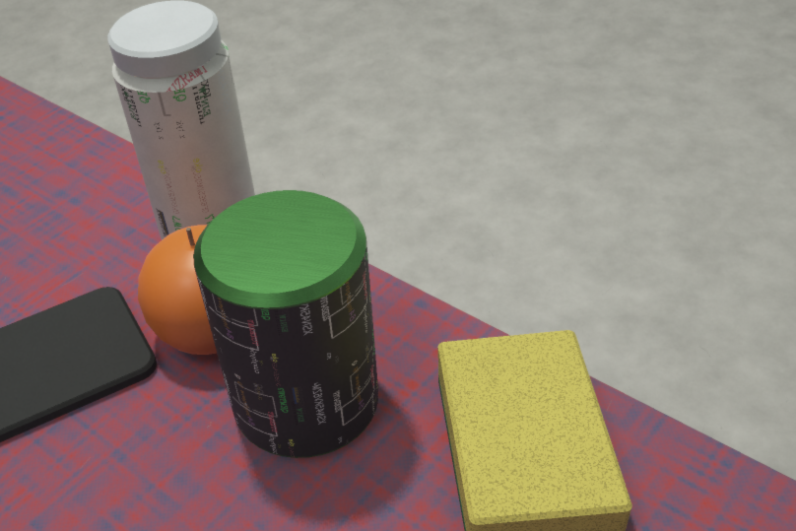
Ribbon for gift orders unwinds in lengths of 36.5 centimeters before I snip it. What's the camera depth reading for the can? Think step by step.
Actual span ≈ 7.0 cm
Edge pixels: (212, 332), (372, 315)
Apparent span = √((372 - 212)² + (332 - 315)²) = 161 px
Focal length ≈ 900 px
Distance from the camera = focal length · actual span / apparent span = 900 · 7.0 / 161 = 39.1 cm
